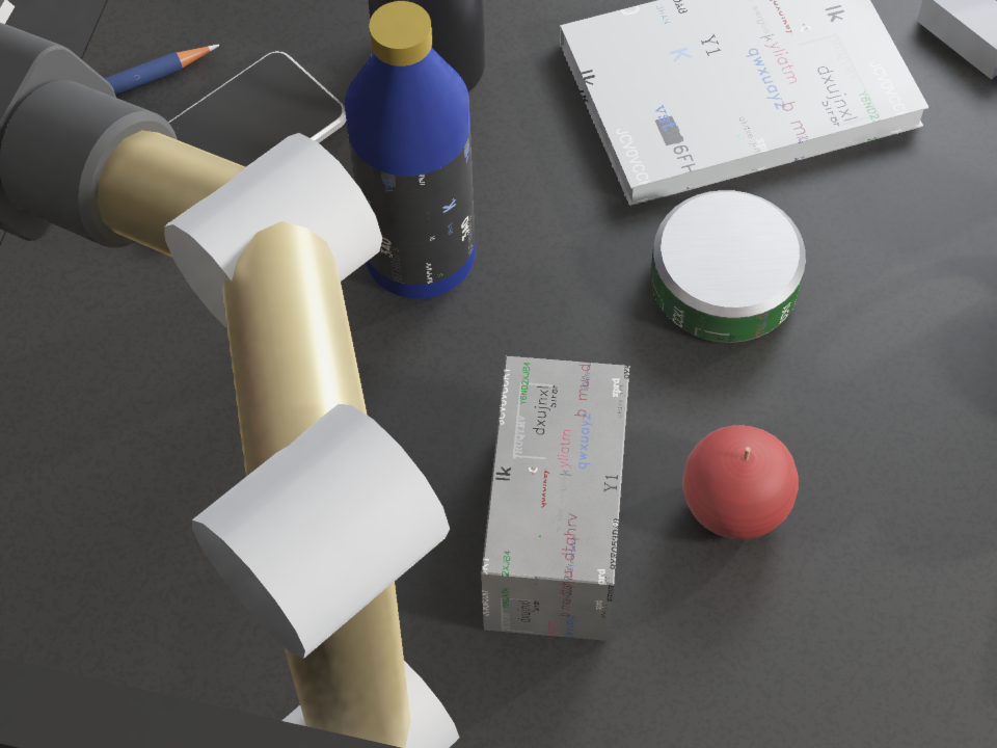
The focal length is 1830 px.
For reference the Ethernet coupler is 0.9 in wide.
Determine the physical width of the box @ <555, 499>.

Edge to edge, the box @ <555, 499> spans 2.5 in.

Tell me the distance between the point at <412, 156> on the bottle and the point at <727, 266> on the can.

From the point at <412, 156> on the bottle to the point at <727, 266> on the can it is 7.8 in.

